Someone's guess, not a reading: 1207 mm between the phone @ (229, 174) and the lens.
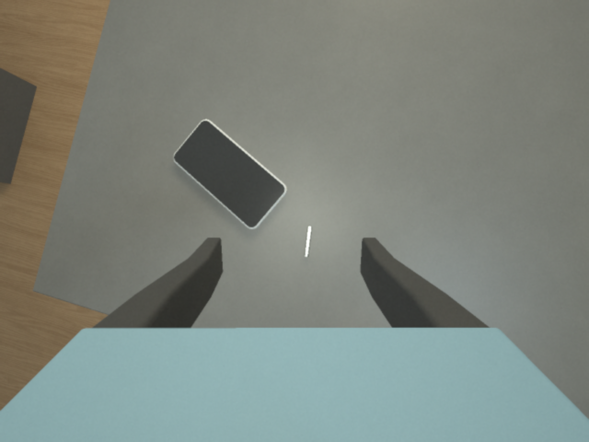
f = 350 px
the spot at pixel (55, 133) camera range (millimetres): 1238
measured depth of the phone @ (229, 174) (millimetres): 466
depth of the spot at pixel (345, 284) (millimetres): 445
